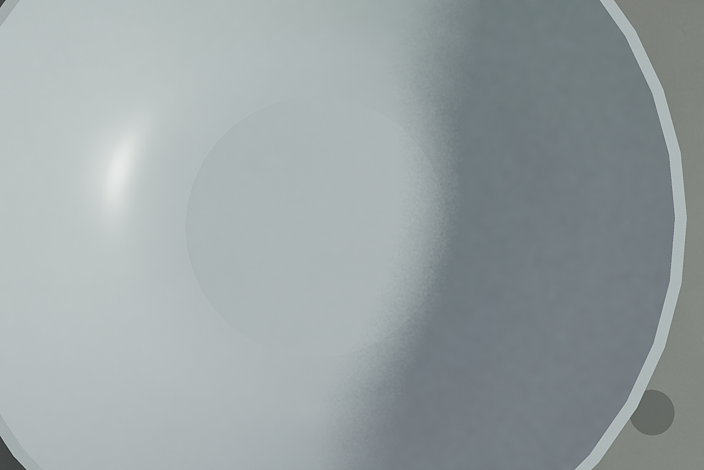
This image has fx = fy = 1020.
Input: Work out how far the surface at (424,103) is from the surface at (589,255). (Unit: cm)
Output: 6.8
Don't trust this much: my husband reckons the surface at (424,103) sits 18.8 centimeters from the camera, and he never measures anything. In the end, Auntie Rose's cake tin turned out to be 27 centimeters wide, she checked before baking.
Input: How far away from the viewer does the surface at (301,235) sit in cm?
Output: 31
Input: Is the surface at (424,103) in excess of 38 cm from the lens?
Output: No.
